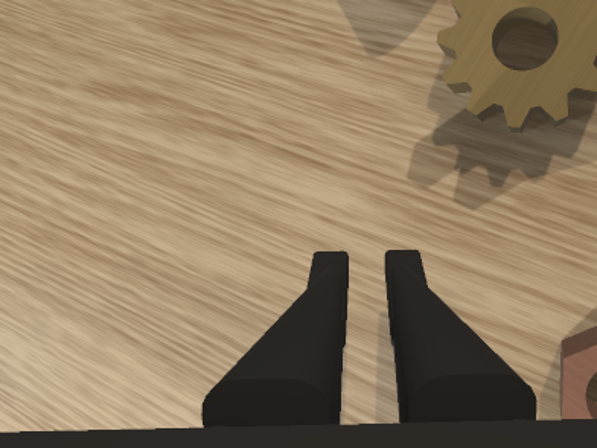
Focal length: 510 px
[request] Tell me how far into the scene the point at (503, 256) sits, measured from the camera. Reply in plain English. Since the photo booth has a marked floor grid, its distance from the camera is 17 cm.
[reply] According to the information above, 17 cm.
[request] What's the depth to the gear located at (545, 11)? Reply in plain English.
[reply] It's 14 cm away.
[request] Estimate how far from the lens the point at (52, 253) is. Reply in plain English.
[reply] 26 cm from the camera.
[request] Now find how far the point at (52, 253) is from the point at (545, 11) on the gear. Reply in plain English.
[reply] 24 cm
